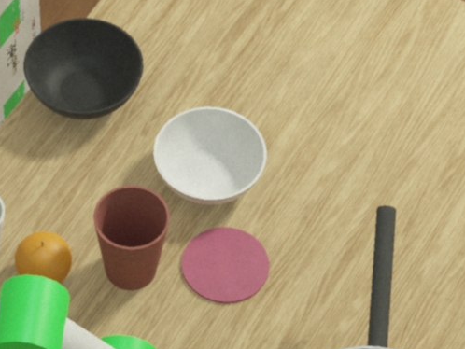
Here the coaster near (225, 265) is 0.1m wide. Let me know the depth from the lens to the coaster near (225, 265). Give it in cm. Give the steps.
Real size = 10.0 cm, as given
Edges: (182, 265), (268, 265)
Apparent size = 268 - 182 = 86 px
Focal length ~ 1980 px
Distance = focal length * real size / apparent size = 1980 * 10.0 / 86 = 230.2 cm
